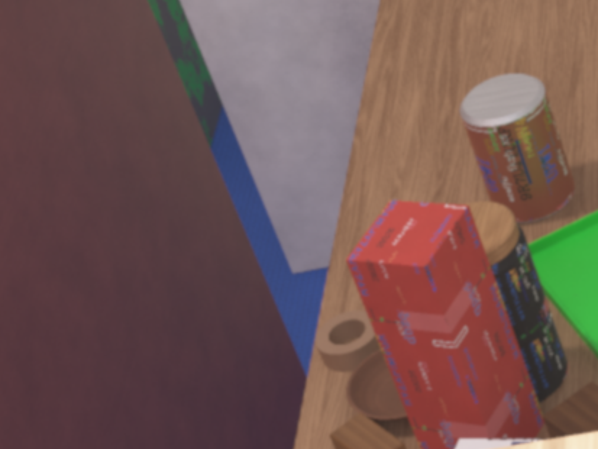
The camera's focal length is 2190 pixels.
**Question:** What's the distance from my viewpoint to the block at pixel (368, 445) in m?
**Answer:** 1.66

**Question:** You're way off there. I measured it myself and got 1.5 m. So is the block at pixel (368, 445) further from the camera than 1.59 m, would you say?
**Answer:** no

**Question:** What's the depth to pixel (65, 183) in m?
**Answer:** 2.08

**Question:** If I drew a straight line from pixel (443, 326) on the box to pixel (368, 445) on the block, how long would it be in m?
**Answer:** 0.15

